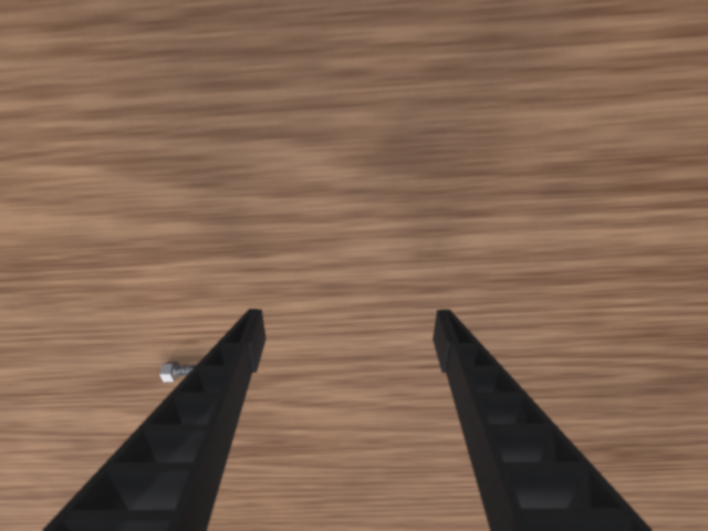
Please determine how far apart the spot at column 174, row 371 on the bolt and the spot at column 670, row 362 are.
Roughly 26 centimetres.
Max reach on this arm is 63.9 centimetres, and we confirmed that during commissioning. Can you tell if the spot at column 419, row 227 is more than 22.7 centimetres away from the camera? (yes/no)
No
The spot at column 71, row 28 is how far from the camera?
Looks like 12.4 centimetres.
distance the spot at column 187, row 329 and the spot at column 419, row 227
It comes to 12.6 centimetres.
